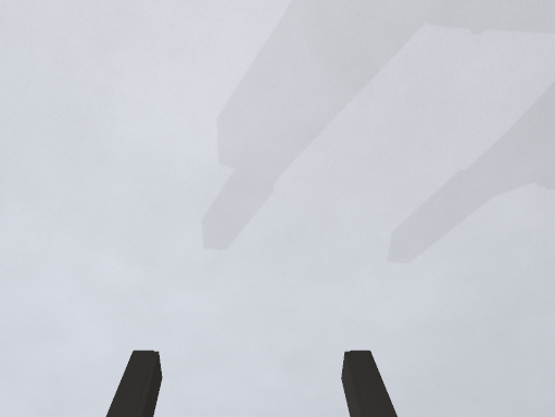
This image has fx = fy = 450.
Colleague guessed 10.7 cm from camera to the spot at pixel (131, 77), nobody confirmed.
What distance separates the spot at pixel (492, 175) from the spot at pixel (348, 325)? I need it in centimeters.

7.8 cm

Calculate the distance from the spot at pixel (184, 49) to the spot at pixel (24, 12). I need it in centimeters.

Straight line: 4.8 cm.

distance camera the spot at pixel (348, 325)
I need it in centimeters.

It's about 18.4 cm away.

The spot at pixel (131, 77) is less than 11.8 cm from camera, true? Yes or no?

No.

